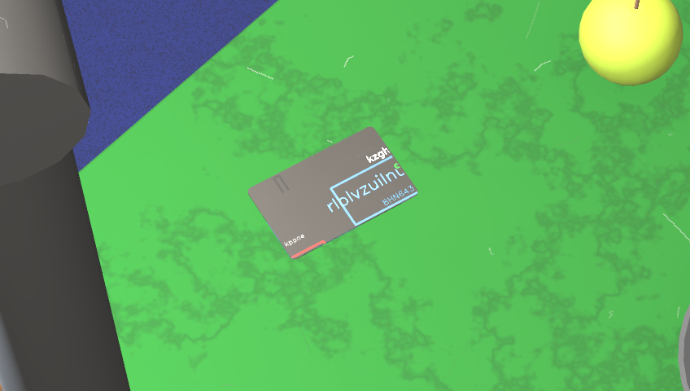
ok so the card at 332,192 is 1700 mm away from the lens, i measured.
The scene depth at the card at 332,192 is 1700 mm.
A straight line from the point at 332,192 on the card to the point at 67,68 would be 833 mm long.
